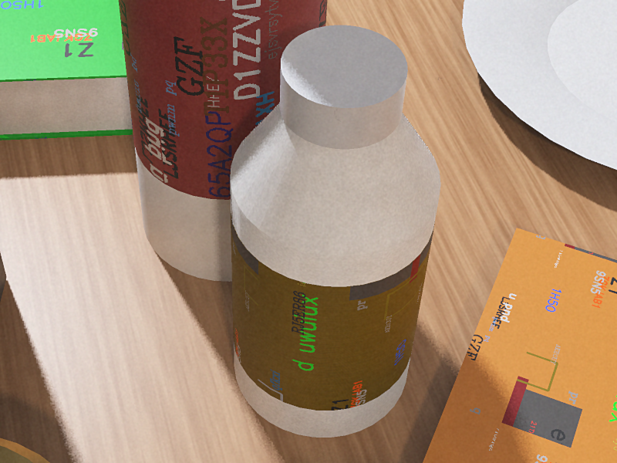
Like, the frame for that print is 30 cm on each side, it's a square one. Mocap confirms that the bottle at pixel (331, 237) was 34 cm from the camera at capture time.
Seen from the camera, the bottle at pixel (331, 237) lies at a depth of 34 cm.
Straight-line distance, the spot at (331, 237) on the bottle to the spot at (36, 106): 22 cm.
